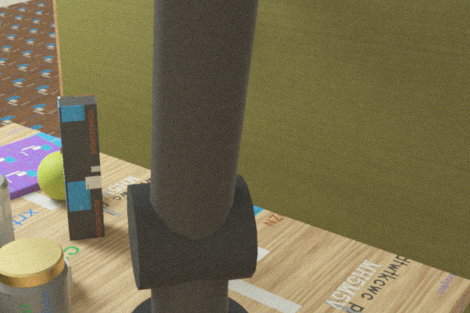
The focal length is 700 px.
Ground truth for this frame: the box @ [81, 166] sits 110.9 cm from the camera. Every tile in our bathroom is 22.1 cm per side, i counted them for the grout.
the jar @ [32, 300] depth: 84.1 cm
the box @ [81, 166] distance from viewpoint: 110.9 cm
